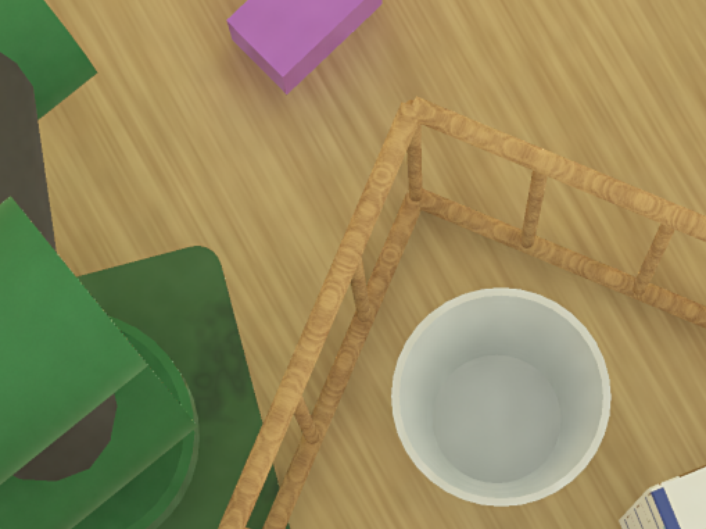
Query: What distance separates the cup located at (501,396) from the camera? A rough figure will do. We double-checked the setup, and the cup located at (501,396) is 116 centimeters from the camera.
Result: 116 centimeters
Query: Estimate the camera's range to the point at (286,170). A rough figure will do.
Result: 118 centimeters
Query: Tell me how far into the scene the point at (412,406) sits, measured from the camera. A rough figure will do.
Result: 111 centimeters
